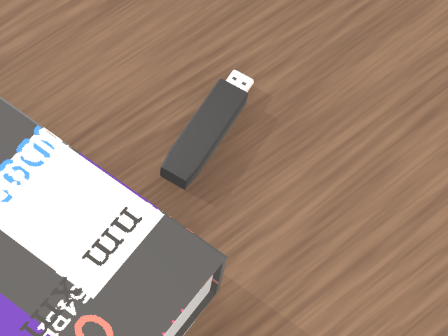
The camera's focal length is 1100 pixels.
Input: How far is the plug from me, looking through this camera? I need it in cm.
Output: Close to 35.3 centimetres.
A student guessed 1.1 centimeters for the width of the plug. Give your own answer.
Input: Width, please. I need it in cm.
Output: The plug: about 1.2 centimetres.
